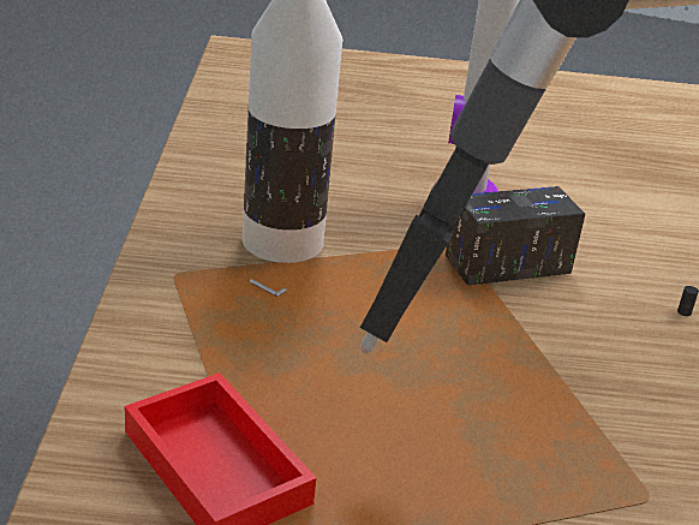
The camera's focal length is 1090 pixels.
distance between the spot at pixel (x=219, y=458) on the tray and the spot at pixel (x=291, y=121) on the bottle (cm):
34.4
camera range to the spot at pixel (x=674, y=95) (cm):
162.6
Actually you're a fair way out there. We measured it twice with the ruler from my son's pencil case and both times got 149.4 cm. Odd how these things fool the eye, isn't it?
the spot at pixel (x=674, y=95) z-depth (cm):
149.4
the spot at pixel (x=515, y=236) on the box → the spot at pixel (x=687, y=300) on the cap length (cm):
17.2
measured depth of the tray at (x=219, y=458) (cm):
80.6
